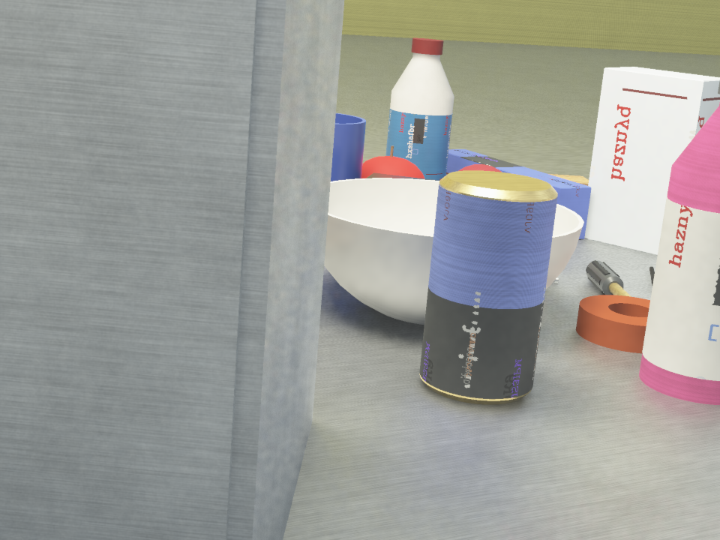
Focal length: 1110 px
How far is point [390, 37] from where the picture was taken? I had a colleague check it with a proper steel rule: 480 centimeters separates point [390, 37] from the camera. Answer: You said it's 480 centimeters.
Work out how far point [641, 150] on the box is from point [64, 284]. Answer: 90.9 centimeters
